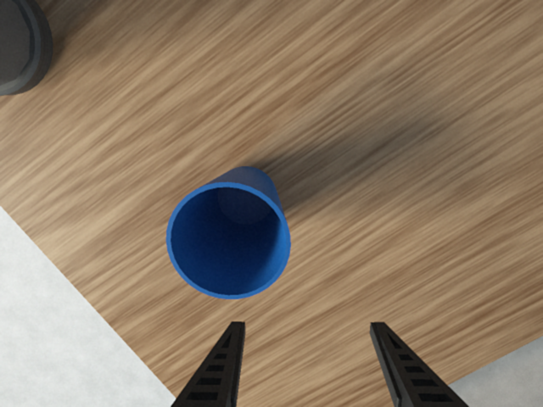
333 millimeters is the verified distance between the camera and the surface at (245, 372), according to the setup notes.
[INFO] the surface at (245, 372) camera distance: 333 millimeters
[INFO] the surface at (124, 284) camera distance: 315 millimeters
